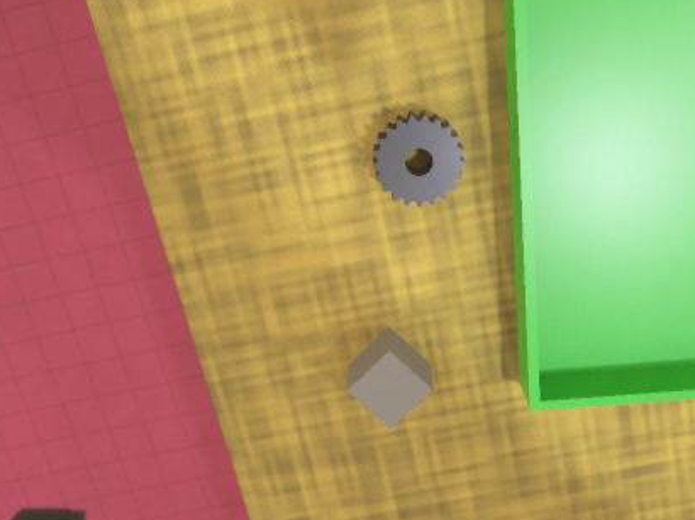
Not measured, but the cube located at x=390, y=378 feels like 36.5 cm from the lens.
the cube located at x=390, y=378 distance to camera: 29.9 cm
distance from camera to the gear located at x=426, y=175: 28.3 cm
